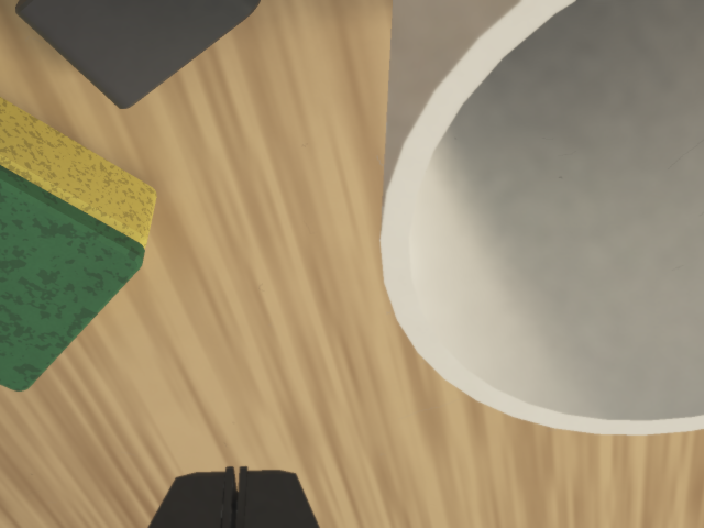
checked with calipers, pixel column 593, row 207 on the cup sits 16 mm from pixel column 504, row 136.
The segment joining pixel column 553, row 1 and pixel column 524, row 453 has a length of 191 mm.
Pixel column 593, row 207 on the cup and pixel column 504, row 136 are 16 mm apart.
